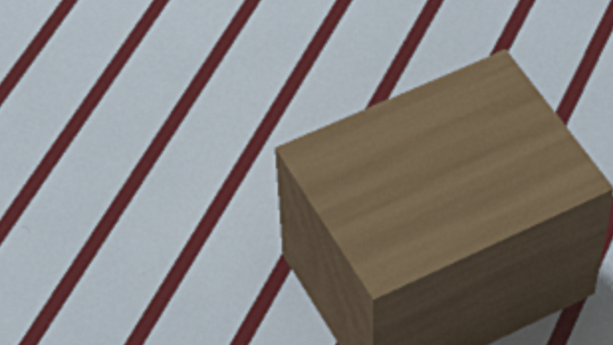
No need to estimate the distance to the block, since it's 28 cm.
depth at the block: 28 cm
